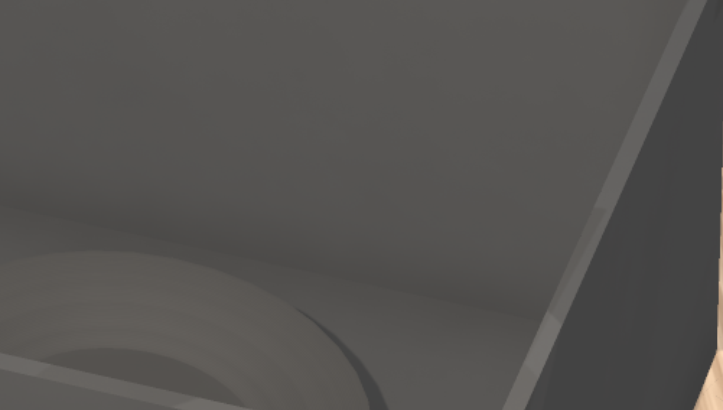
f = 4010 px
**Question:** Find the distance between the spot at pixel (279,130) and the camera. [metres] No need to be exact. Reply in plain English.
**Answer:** About 1.7 metres.

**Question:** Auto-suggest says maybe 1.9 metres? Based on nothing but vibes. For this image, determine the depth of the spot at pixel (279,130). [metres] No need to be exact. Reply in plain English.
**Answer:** Close to 1.7 metres.

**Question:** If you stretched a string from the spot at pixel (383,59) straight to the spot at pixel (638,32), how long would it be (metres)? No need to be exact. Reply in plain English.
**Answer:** It's about 0.1 metres.

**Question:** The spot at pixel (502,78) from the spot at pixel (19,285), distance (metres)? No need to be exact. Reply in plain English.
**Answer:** approx 0.2 metres

